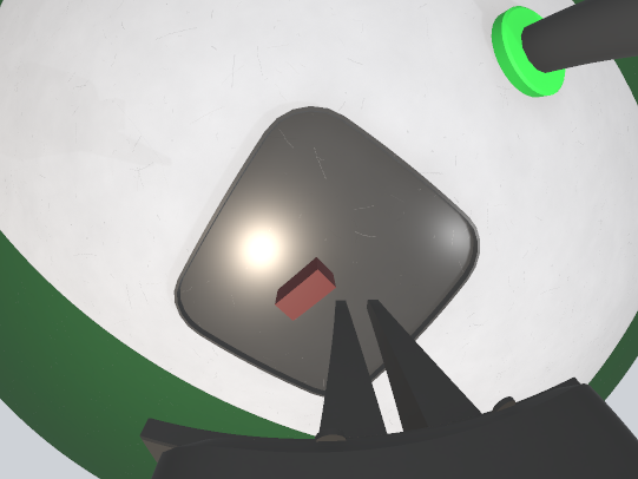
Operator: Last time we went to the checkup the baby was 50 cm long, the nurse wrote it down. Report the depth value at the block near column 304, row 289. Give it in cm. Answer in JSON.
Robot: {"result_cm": 21}
